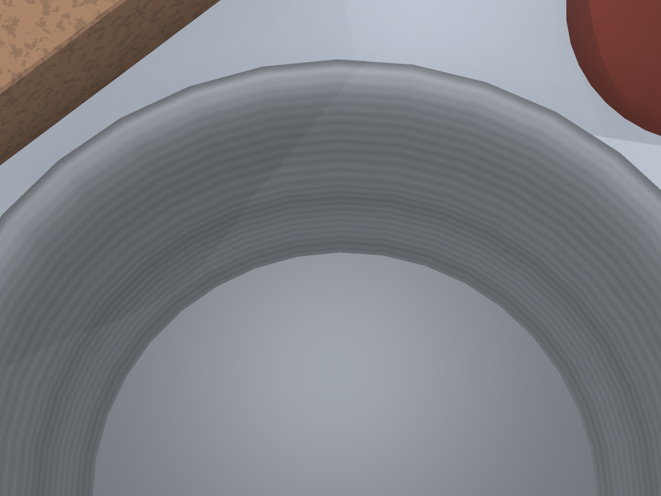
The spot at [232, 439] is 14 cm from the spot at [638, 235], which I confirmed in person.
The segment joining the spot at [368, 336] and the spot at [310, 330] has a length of 1.8 cm.
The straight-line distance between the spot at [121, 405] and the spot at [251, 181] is 8.1 cm.
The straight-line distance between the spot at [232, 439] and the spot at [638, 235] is 14 cm.
